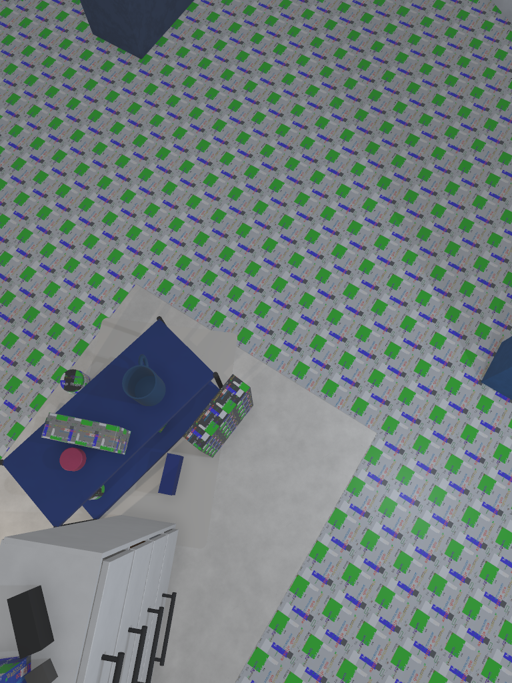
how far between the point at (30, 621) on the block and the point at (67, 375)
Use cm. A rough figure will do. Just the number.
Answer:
77
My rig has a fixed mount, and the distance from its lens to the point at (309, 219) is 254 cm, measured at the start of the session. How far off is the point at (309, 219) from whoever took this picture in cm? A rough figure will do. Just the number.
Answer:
254
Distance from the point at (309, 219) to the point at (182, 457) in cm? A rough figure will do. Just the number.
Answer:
158
